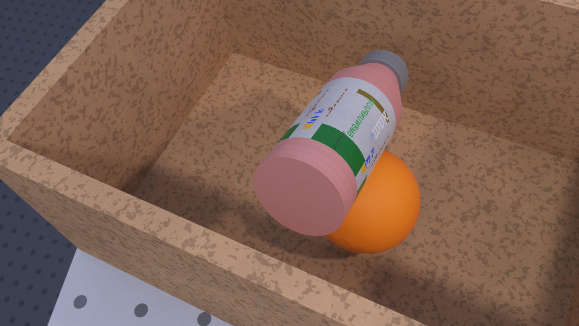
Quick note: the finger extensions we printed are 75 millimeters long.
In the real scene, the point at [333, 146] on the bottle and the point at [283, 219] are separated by 44 millimeters, point to point.
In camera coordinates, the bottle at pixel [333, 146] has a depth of 229 millimeters.
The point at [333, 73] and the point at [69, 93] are 187 millimeters apart.
